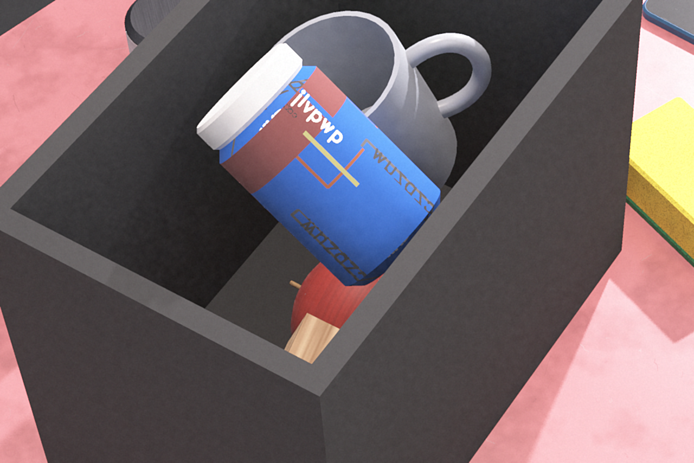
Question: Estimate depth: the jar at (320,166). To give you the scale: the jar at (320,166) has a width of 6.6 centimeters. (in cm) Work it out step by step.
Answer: True size ≈ 6.6 cm (from the question)
Edge pixels: (272, 215), (369, 119)
Size in the image = √((369 − 272)² + (215 − 119)²) = 136 px
Focal length ≈ 2040 px
Distance = focal length × true size / size in the image = 2040 × 6.6 / 136 = 99.0 cm
